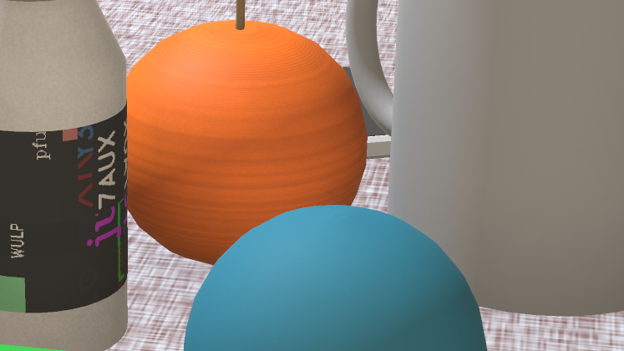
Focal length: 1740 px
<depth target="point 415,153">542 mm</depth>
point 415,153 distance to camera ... 542 mm
